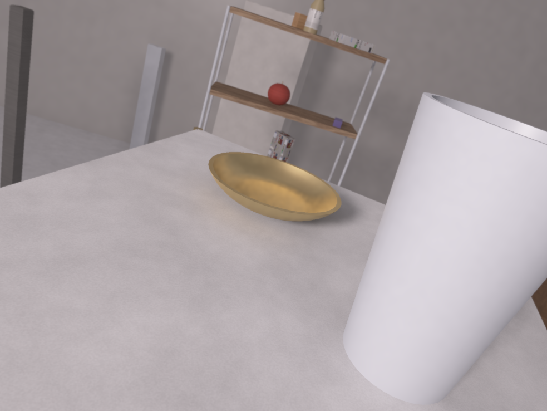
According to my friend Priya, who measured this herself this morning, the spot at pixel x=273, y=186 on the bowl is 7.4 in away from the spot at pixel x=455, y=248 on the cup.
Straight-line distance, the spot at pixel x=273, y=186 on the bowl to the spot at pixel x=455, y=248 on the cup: 7.4 in.
